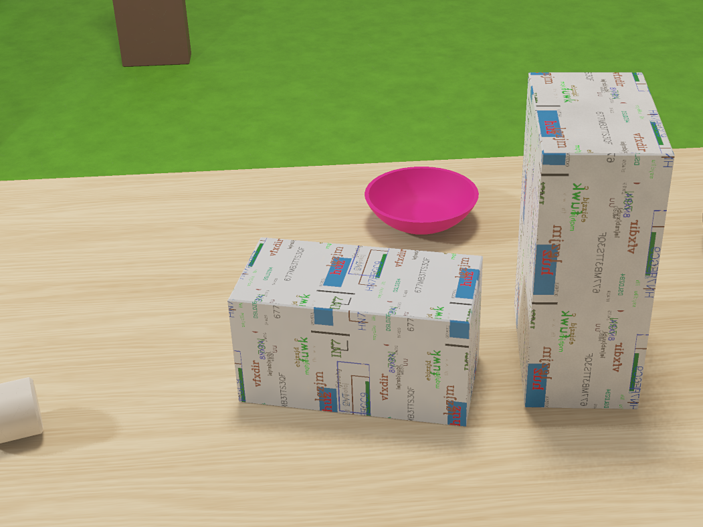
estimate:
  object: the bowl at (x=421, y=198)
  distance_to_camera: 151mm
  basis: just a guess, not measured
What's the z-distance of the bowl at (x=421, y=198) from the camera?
803mm.
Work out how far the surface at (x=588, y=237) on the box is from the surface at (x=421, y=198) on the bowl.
266mm.
